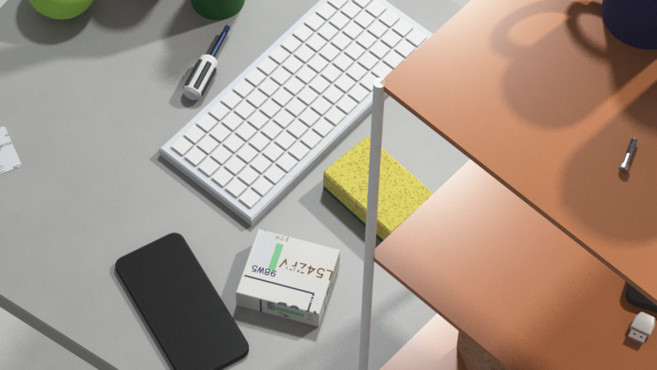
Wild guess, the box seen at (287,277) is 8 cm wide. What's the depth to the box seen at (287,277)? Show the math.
True size ~ 8.9 cm
Endpoints: (245, 266), (331, 288)
Apparent size = sqrt((331 - 245)**2 + (288 - 266)**2) = 89 px
Focal length ~ 2130 px
Depth = focal length * true size / apparent size = 2130 * 8.9 / 89 = 213.0 cm
